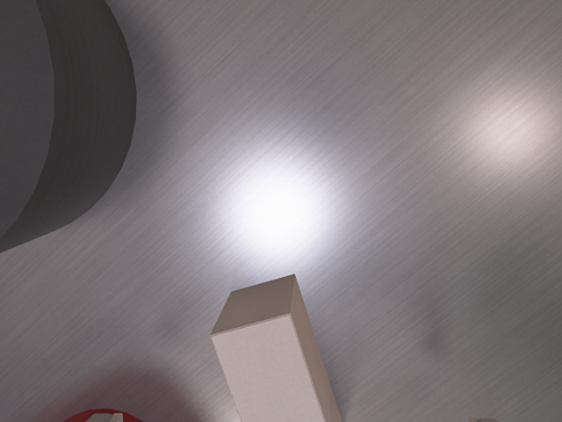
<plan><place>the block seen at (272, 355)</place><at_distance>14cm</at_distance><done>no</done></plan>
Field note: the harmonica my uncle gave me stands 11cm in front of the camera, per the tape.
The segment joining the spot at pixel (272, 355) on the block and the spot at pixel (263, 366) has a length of 0.4cm.
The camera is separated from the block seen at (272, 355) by 12.5cm.
